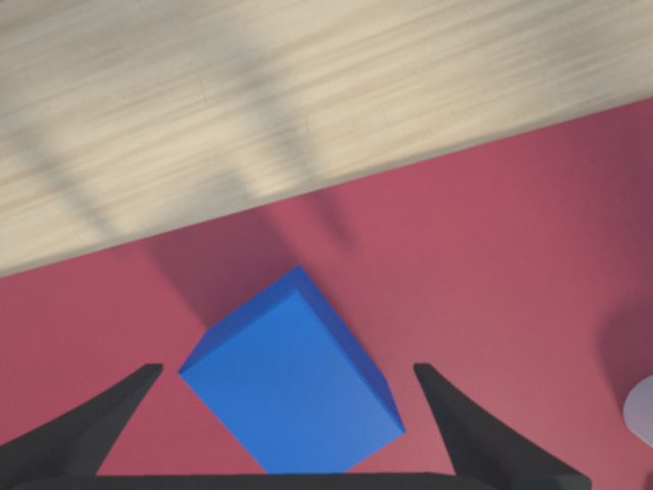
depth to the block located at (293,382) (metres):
0.129
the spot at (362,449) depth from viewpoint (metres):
0.135
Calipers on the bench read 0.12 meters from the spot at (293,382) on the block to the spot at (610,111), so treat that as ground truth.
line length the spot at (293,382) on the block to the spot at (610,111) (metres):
0.12
